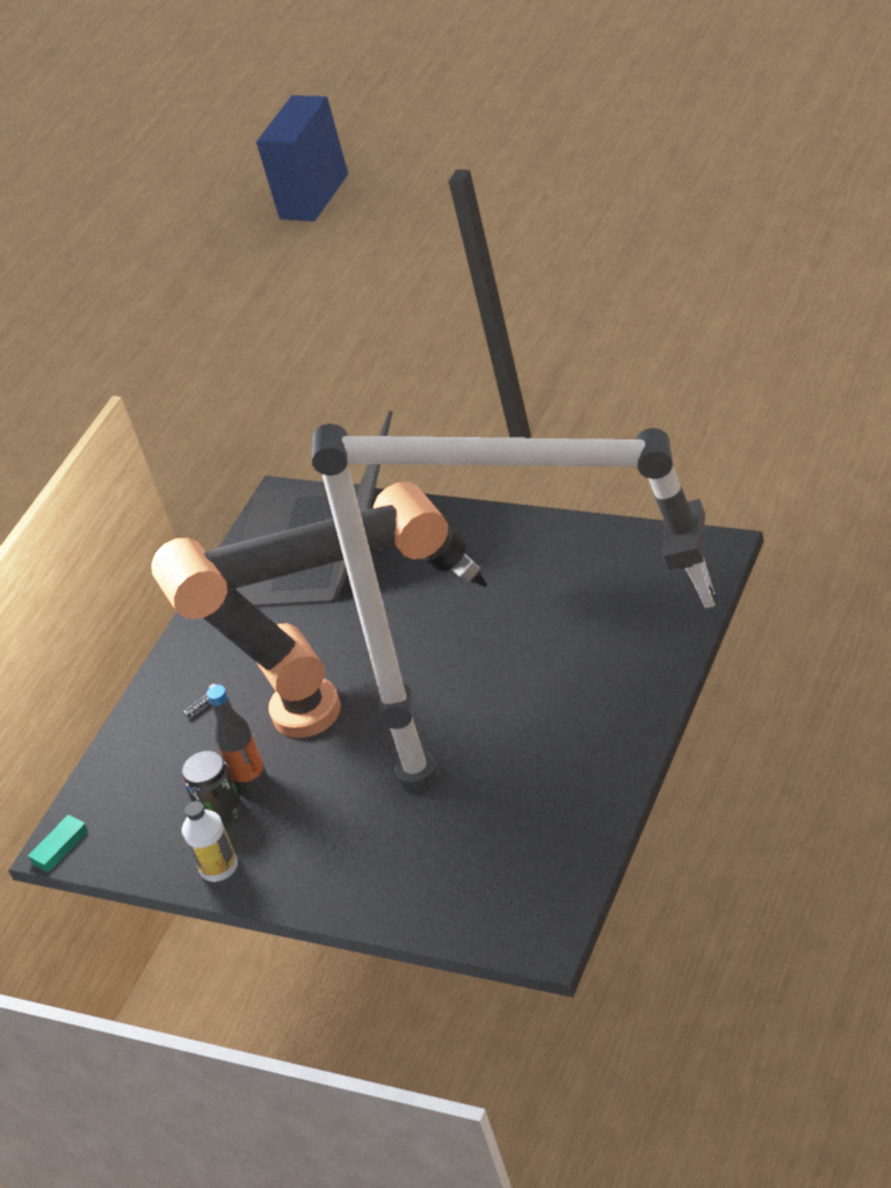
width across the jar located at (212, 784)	7 centimetres
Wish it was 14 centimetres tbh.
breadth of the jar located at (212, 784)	7 centimetres
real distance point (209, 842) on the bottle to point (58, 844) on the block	32 centimetres
